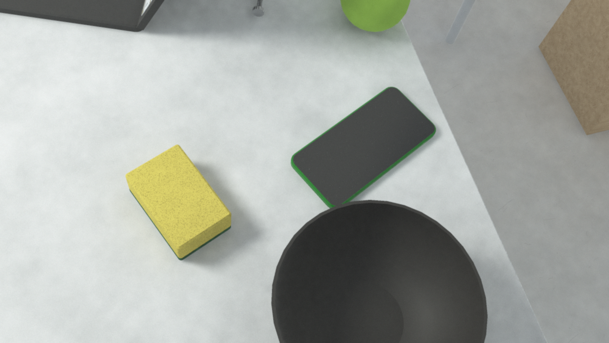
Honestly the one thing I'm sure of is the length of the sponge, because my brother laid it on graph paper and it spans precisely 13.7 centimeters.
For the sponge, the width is 8.9 centimeters.
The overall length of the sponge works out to 13.7 centimeters.
